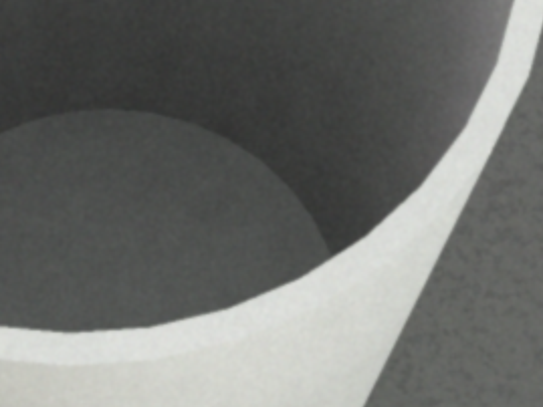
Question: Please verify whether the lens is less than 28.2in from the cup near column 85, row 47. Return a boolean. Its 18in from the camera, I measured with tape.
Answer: true

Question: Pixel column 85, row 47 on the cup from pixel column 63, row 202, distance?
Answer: 0.8in

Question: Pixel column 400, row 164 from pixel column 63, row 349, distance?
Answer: 3.3in

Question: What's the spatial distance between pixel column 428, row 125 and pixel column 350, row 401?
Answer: 1.2in

